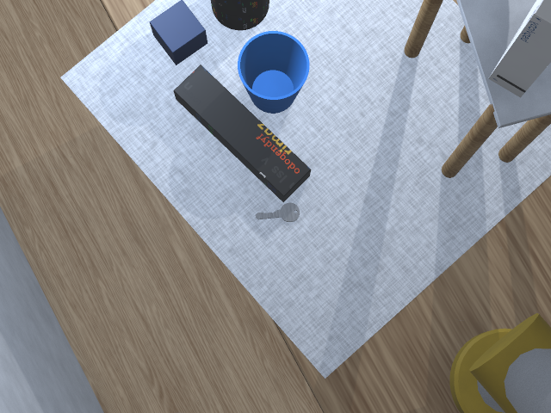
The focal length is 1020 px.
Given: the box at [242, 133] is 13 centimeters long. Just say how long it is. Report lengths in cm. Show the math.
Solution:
Actual size ~ 13.0 cm (as stated)
Answer: 13.0 cm
